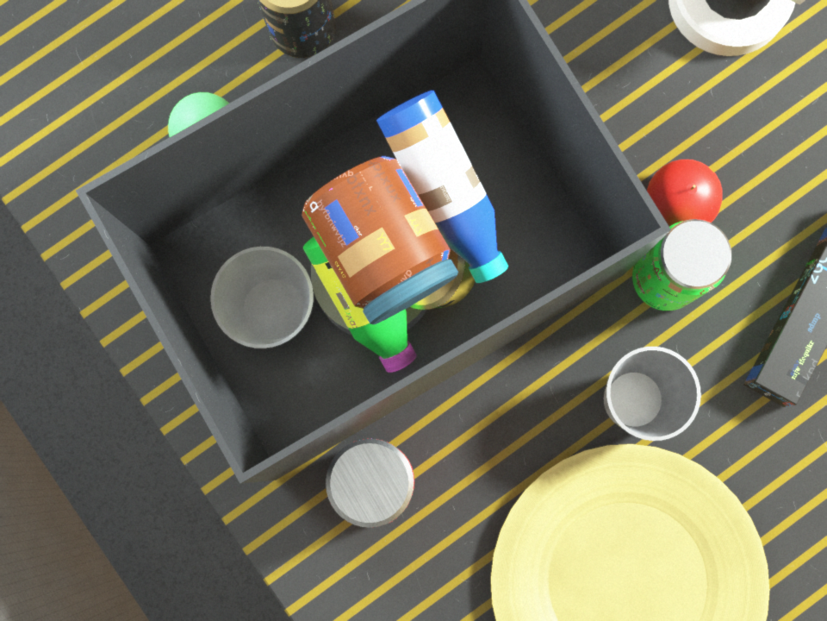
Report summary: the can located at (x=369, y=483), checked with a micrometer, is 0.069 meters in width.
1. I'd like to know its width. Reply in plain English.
The width of the can located at (x=369, y=483) is 0.069 meters.
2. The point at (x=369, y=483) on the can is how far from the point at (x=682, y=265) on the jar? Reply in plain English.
Taking depth into account, the point at (x=682, y=265) on the jar and the point at (x=369, y=483) on the can are 0.303 meters apart.
